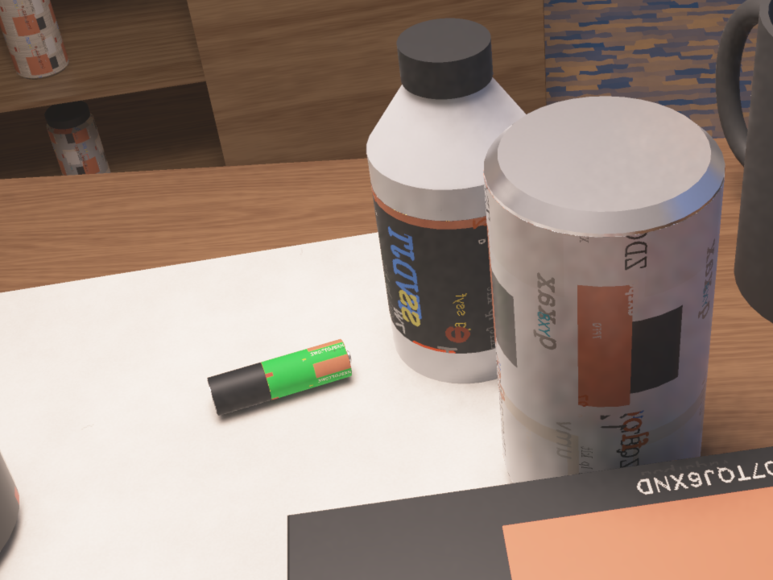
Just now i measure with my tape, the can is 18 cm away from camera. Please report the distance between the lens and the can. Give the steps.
Depth = 18.0 cm (as stated)
So the depth is 18.0 cm.
